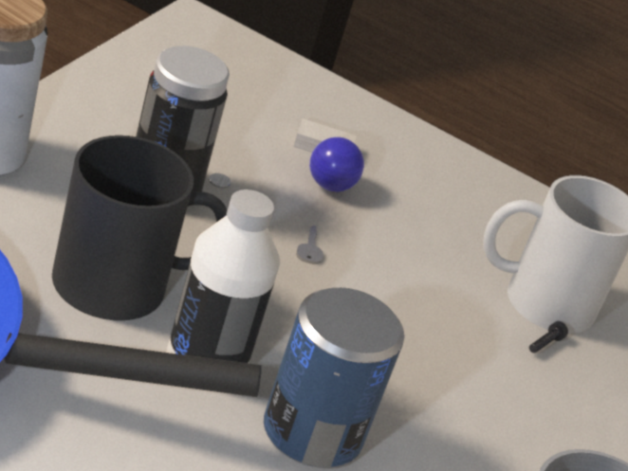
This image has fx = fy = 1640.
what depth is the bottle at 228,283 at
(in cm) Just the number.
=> 111.6
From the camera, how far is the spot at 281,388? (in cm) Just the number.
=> 112
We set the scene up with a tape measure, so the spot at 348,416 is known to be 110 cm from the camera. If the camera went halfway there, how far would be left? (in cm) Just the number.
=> 55
